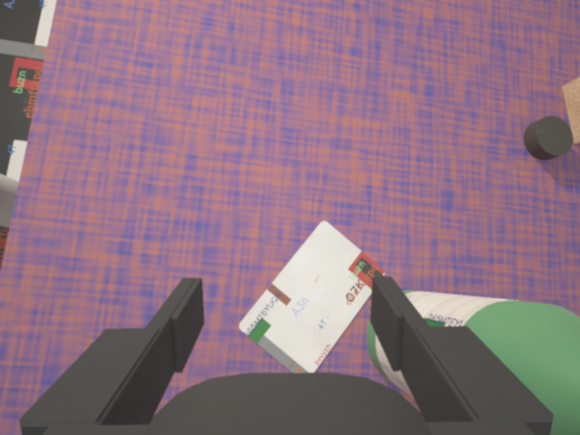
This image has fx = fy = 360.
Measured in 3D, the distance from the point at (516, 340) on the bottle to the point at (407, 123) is 7 inches.
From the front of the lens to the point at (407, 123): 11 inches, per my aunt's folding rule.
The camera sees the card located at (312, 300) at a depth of 10 inches.
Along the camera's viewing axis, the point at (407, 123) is 11 inches out.
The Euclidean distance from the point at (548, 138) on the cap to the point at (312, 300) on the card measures 9 inches.
